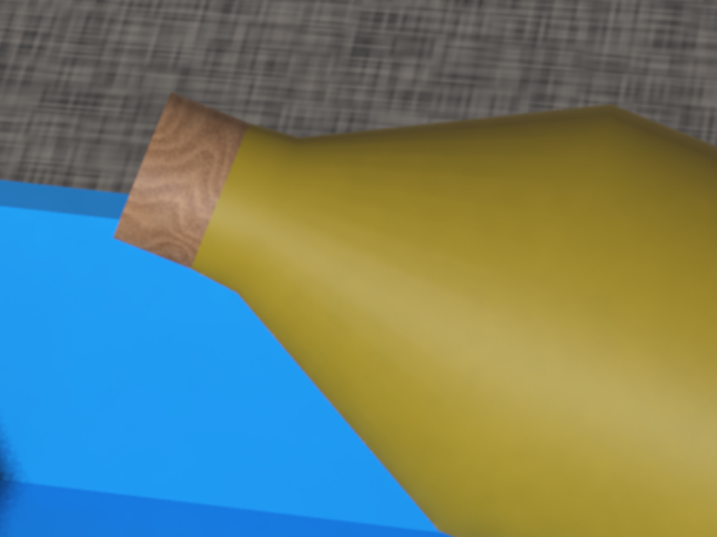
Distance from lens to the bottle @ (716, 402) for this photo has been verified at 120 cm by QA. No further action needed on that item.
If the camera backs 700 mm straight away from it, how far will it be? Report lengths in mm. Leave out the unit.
1900

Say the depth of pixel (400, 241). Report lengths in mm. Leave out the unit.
1215

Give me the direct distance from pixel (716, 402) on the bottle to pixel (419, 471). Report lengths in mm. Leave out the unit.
68

